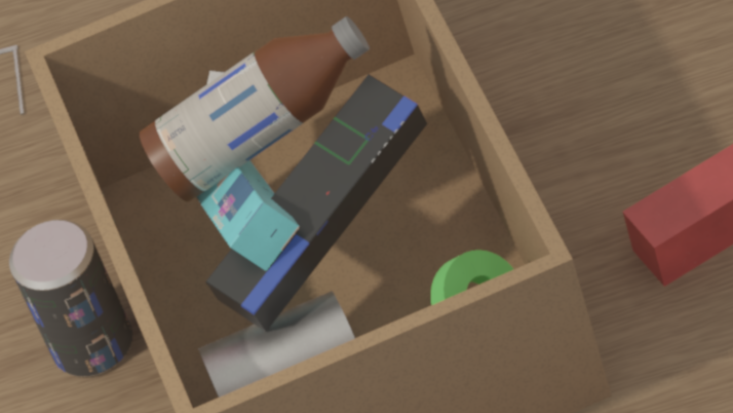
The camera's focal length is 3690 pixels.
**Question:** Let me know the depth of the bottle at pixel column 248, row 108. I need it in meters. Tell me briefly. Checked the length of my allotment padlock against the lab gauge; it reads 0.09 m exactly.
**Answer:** 2.73 m or so.

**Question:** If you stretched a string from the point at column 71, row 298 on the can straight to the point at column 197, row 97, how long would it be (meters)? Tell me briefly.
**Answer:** It's about 0.18 m.

